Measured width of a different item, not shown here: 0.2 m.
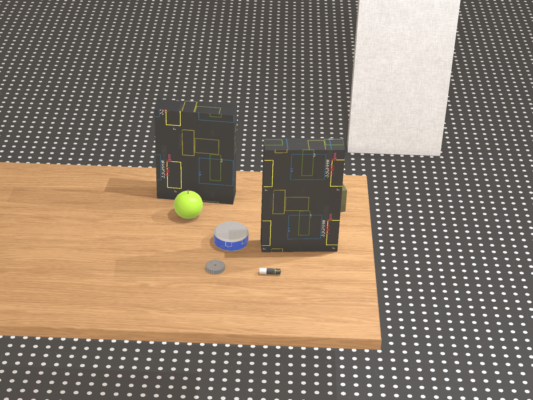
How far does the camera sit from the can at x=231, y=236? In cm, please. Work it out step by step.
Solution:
Physical size ≈ 8.3 cm
Opposite edges: (213, 236), (248, 236)
Size in pixels = 248 − 213 = 35 px
Focal length ≈ 1140 px
Distance = focal length × physical size / size in pixels = 1140 × 8.3 / 35 = 270.3 cm
